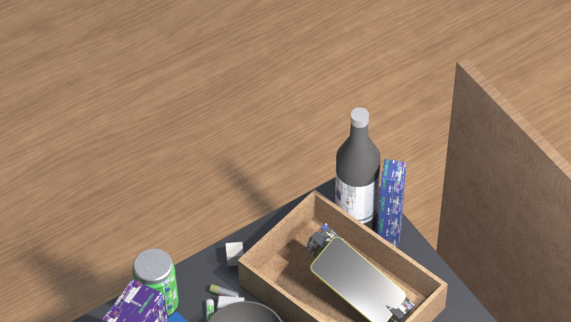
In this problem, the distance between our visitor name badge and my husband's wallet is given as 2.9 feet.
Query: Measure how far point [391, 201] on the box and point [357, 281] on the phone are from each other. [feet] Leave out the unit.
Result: 0.5
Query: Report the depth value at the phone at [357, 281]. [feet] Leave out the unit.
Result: 8.9
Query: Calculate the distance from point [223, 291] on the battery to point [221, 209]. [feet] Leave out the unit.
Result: 4.2
